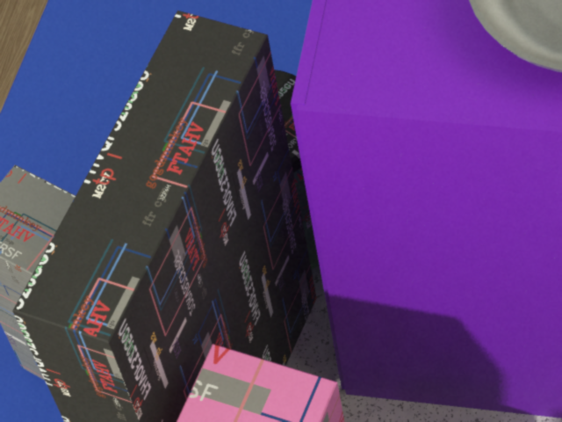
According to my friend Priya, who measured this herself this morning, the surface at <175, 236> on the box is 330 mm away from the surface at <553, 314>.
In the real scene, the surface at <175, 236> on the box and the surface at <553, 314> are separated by 330 mm, point to point.
